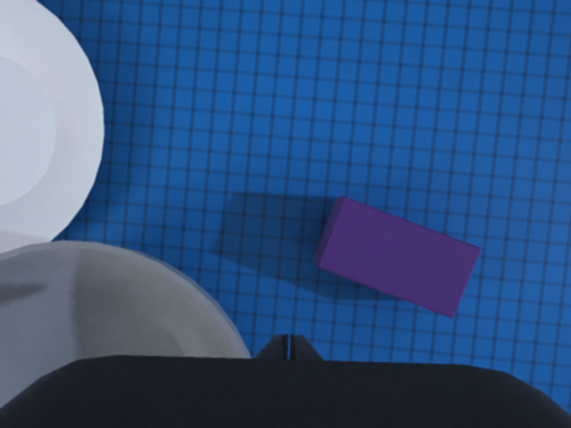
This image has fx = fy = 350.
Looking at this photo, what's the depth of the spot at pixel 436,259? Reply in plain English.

The spot at pixel 436,259 sits about 7 in away.

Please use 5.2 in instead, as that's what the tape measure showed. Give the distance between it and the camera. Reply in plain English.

The stated value is 5.2 in.

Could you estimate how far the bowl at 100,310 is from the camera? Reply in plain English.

That's 6.2 in.

